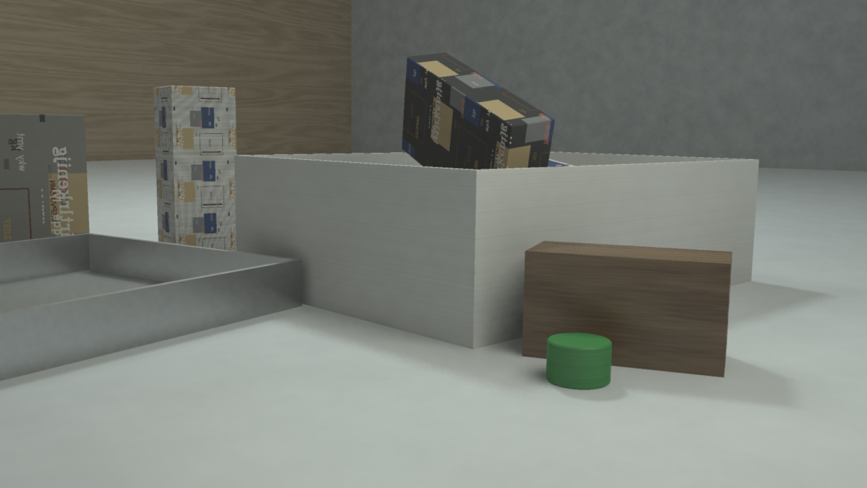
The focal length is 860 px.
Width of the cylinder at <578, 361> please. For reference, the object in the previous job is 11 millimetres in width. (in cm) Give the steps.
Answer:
Distance ≈ 49.4 cm
Edge pixels: (546, 360), (610, 362)
Span in pixels = √((610 - 546)² + (362 - 360)²) = 64 px
Physical span = distance · span in pixels / focal length = 49.4 · 64 / 860 = 3.7 cm
